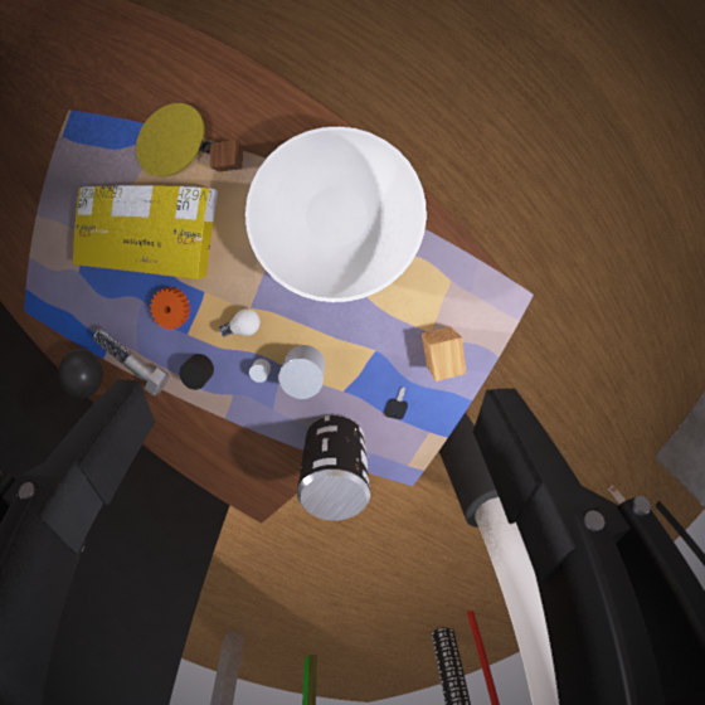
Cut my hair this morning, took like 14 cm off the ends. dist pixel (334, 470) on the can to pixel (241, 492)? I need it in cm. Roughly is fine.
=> 23 cm
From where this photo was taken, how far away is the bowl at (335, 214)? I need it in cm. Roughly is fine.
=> 32 cm
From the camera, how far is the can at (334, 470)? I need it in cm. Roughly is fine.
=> 30 cm
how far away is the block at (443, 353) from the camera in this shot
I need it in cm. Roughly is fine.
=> 33 cm
